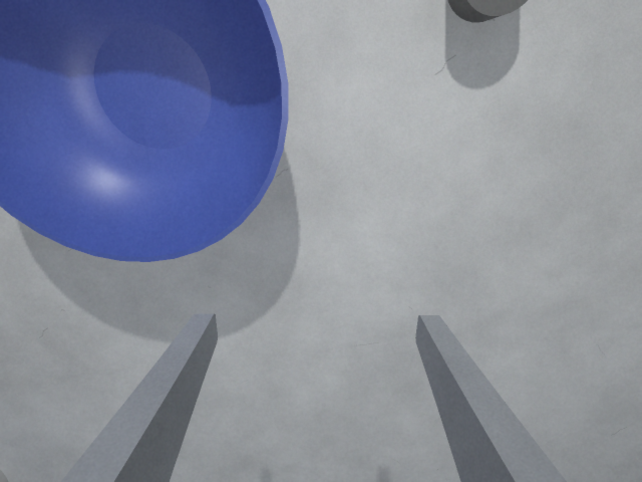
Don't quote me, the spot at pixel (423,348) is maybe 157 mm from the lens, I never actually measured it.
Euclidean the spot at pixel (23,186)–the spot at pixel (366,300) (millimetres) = 220
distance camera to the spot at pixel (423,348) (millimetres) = 124
